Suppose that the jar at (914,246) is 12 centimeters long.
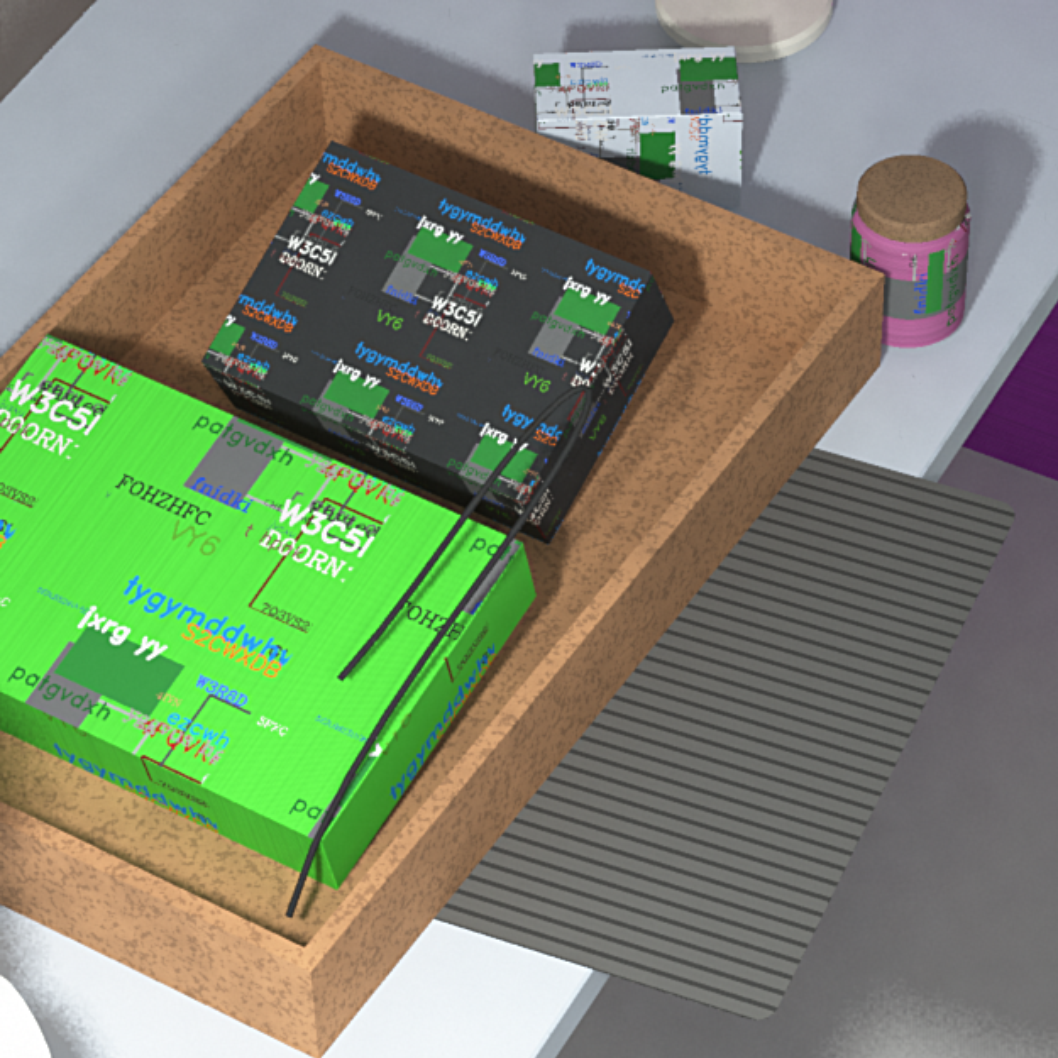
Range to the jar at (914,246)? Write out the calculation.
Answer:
Physical size = 12.0 cm (from the question)
Edge pixels: (909, 154), (909, 347)
Size in pixels = 347 - 154 = 193 px
Focal length ≈ 4500 px
Depth = focal length · physical size / size in pixels = 4500 · 12.0 / 193 = 279.8 cm
